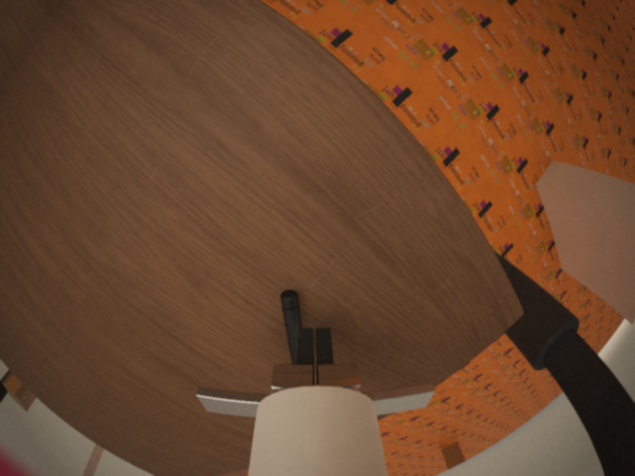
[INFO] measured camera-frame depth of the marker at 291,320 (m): 0.16
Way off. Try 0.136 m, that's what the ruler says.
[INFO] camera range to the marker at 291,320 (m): 0.136
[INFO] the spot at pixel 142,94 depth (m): 0.095
